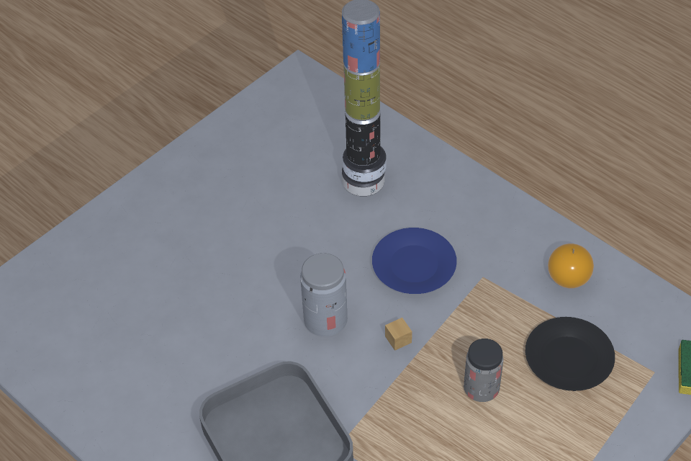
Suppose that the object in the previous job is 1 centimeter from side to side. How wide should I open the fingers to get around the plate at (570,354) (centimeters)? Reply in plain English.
Close to 15 centimeters.

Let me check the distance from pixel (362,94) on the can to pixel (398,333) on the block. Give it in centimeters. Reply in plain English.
Estimated: 44 centimeters.

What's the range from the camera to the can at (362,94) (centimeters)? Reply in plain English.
It's roughly 229 centimeters from the lens.

